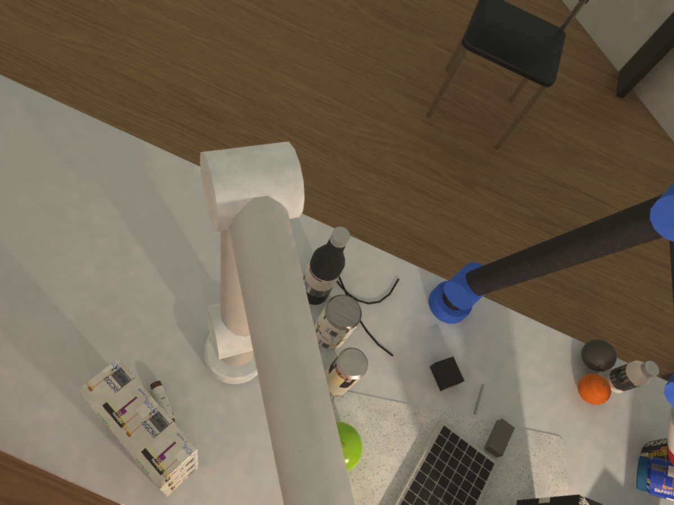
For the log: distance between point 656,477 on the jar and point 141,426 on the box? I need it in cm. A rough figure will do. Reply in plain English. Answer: The segment joining point 656,477 on the jar and point 141,426 on the box has a length of 82 cm.
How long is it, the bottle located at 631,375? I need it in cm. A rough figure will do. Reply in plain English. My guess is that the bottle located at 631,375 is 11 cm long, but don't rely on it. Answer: The span of the bottle located at 631,375 along its longest direction is 10 cm.
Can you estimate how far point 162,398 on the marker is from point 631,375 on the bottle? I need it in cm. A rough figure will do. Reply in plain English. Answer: Point 631,375 on the bottle and point 162,398 on the marker are 89 cm apart.
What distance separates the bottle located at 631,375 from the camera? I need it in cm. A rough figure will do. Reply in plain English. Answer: Seen from the camera, the bottle located at 631,375 lies at a depth of 103 cm.
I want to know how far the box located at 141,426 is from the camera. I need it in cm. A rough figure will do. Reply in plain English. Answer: The box located at 141,426 is at a depth of 65 cm.
